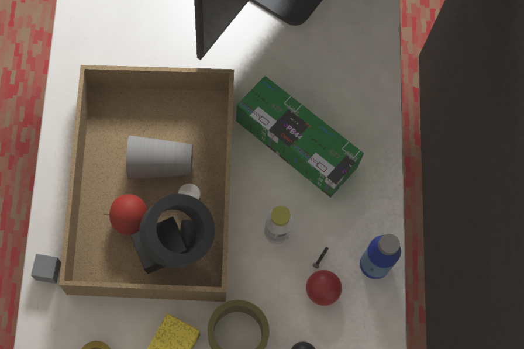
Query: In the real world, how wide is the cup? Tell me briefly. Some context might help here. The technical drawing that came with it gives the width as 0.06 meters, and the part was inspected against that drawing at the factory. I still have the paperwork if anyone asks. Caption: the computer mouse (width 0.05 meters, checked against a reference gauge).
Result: The span of the cup from edge to edge is 0.06 meters.
